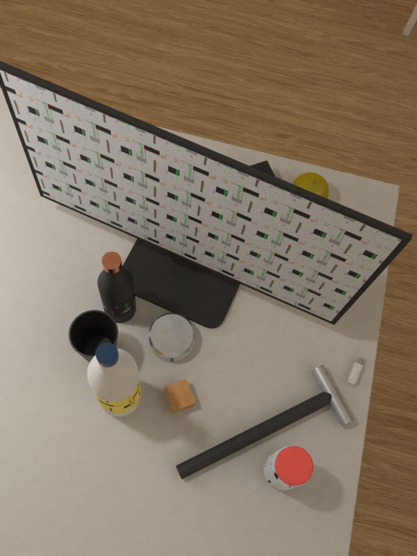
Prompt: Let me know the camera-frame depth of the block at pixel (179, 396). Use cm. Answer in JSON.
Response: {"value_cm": 109.1}

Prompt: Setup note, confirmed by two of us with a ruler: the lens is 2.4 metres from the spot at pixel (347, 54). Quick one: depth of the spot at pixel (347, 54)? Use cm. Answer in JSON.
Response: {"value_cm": 240}

